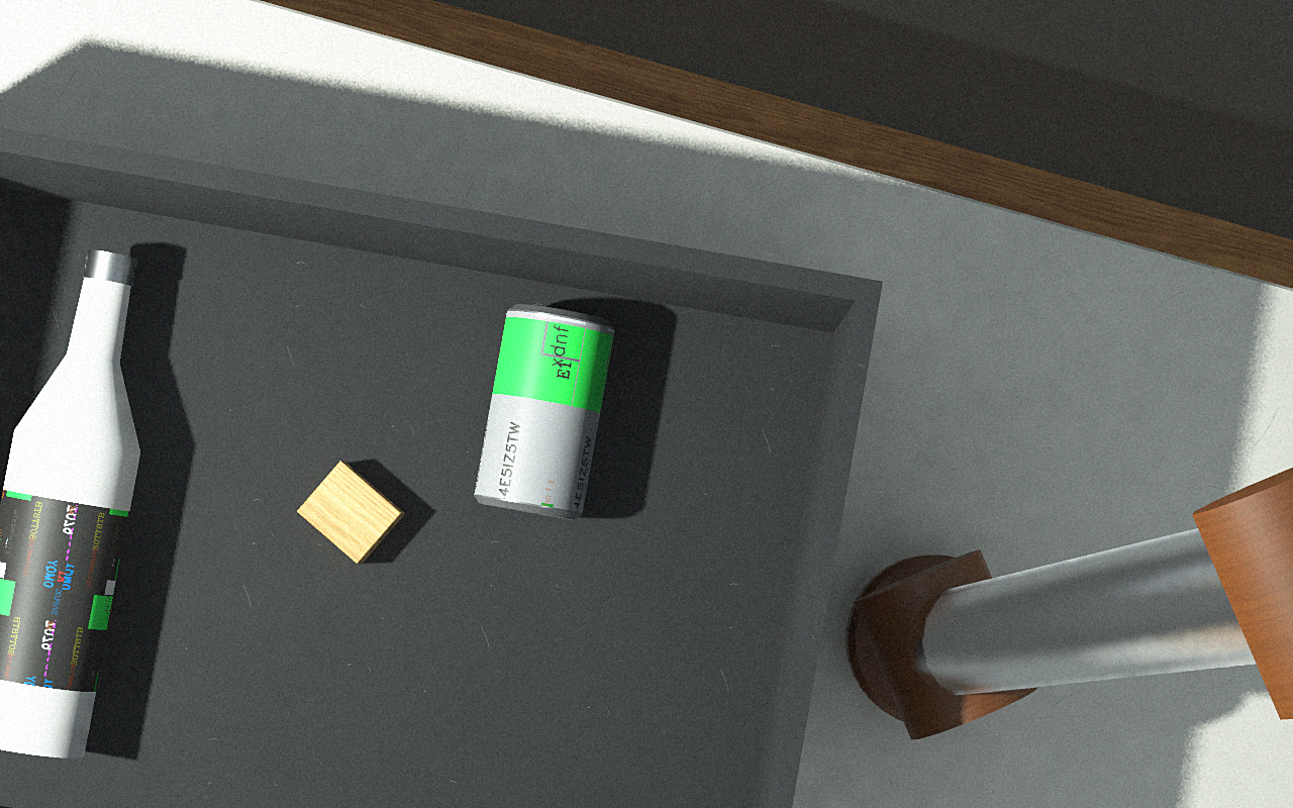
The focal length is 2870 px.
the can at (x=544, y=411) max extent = 12 cm
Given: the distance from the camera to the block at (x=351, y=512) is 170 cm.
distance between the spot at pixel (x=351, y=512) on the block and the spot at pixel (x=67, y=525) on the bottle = 17 cm
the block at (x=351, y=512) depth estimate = 170 cm
